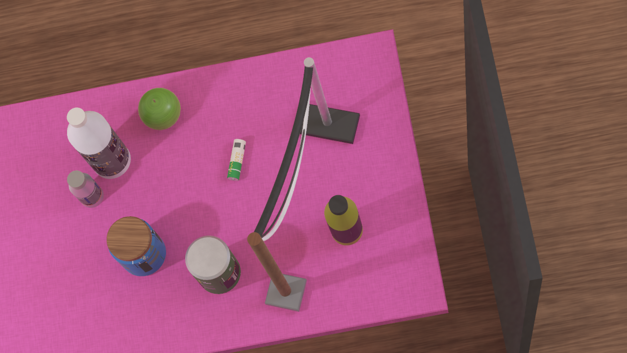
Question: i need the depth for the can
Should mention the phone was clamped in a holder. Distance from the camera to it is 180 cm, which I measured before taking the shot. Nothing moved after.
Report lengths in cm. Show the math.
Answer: Distance from the camera ≈ 180.0 cm (from the question)
There's nothing to calculate: the depth is 180.0 cm.
